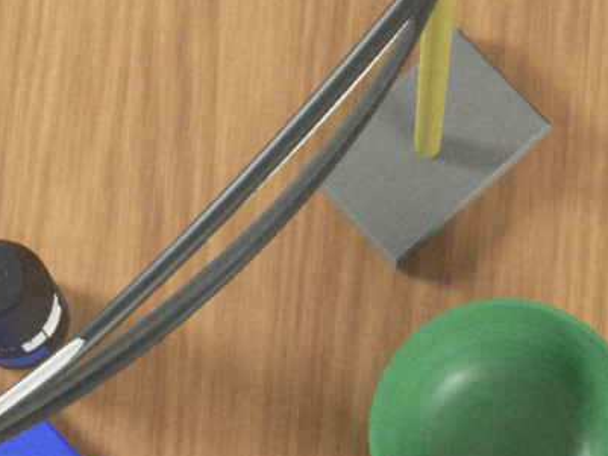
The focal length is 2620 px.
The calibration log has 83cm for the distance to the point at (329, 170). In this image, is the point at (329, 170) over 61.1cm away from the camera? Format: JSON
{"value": true}
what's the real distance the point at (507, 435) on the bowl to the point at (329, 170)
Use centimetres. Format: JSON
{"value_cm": 14.5}
